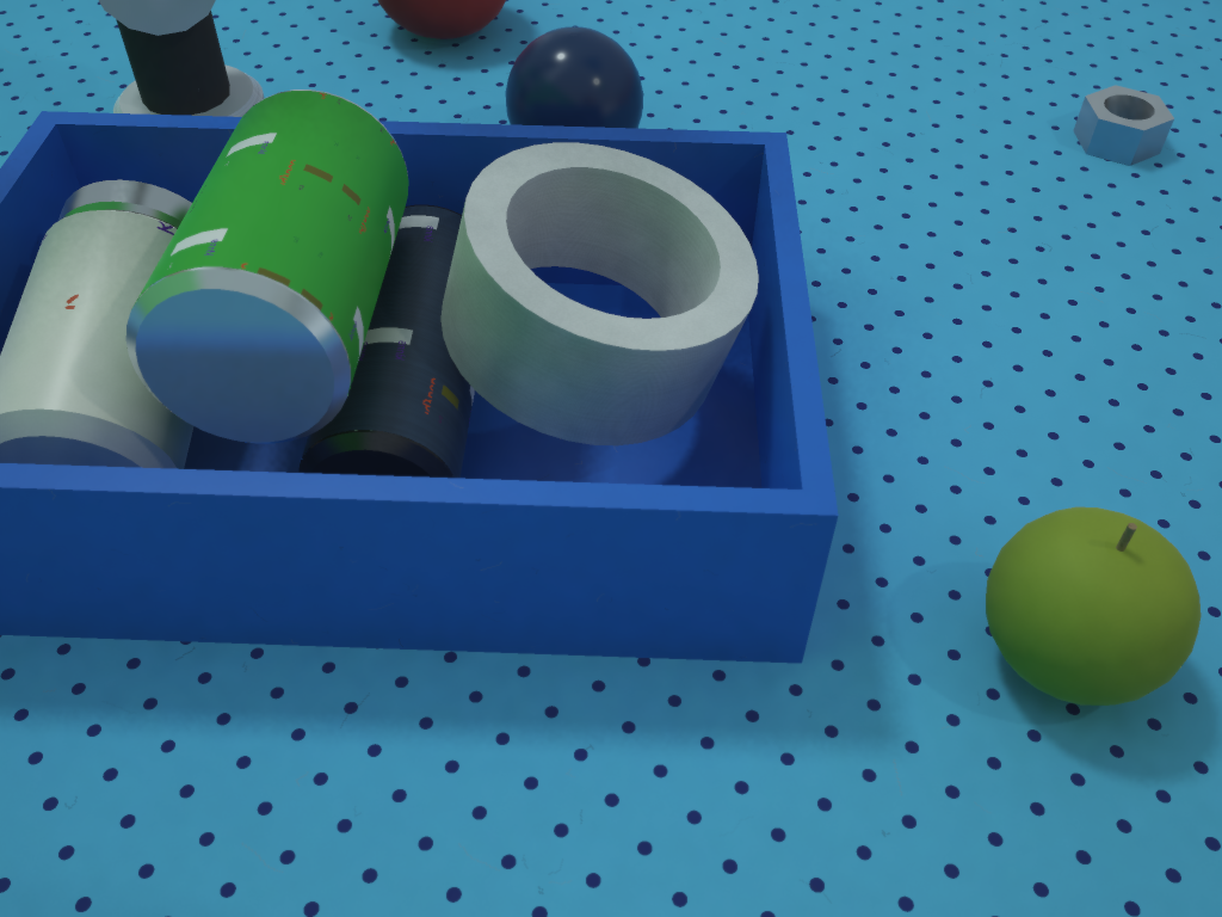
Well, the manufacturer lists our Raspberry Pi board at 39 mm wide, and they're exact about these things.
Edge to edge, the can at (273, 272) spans 63 mm.
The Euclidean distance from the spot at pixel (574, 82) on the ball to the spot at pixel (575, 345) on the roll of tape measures 210 mm.
